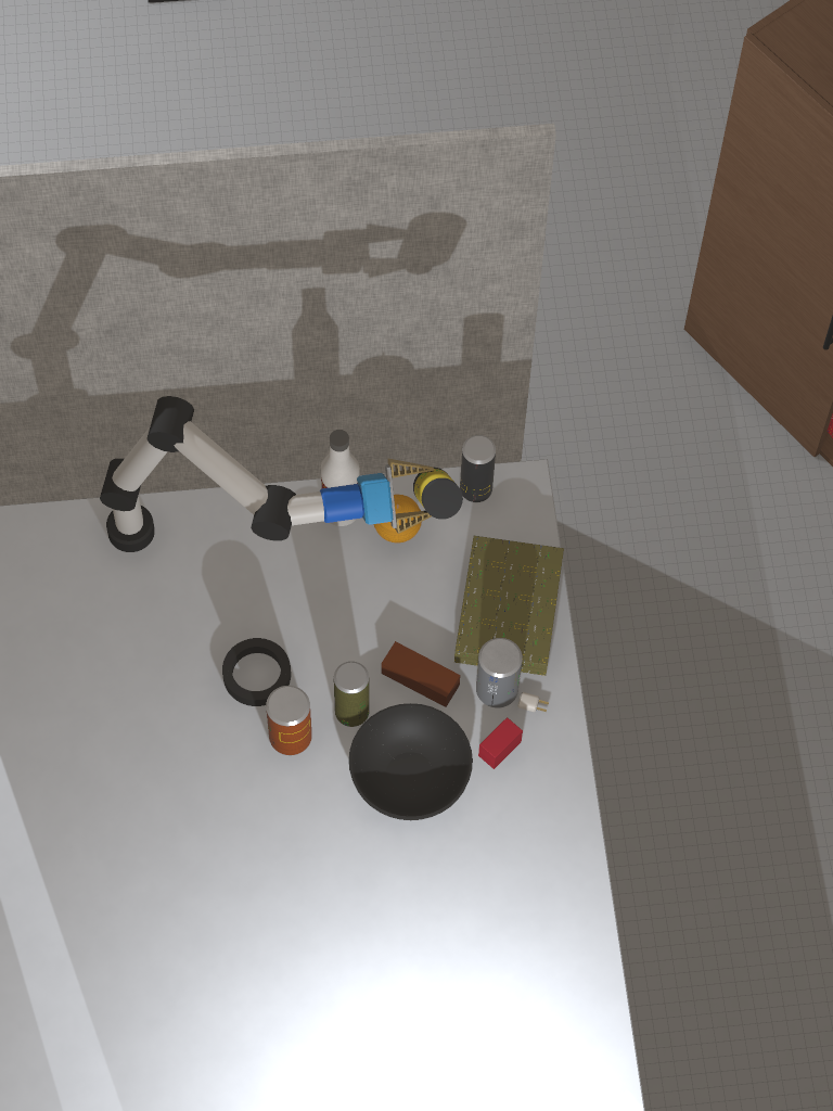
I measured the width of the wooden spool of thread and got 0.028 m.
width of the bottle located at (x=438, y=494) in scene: 0.06 m
